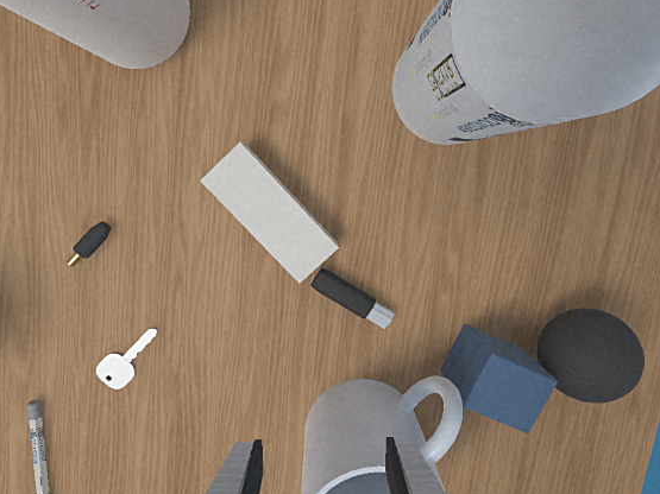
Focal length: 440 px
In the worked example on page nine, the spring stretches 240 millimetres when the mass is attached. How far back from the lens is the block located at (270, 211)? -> approx. 262 millimetres
